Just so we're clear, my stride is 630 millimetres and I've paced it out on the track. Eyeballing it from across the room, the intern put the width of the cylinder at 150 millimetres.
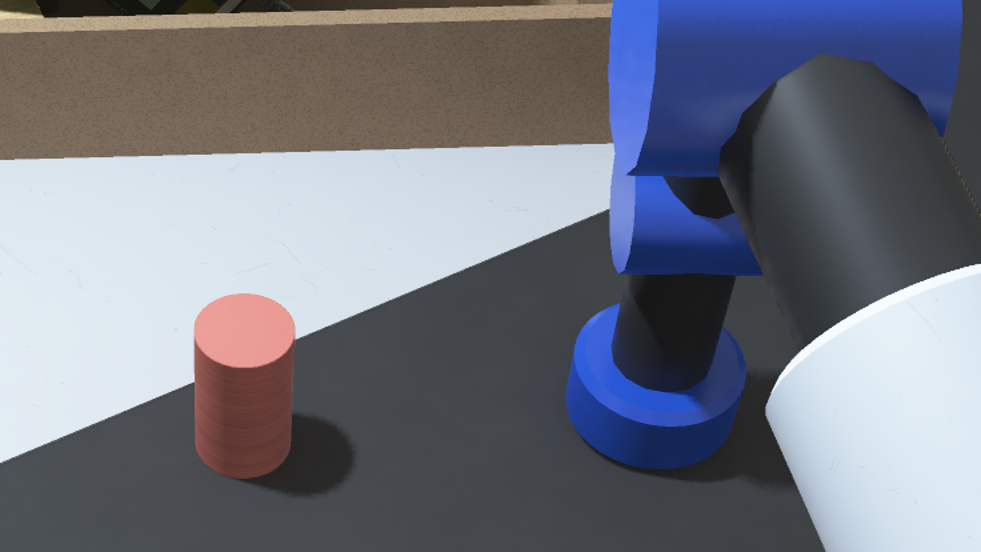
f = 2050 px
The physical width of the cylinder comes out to 38 millimetres.
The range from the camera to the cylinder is 794 millimetres.
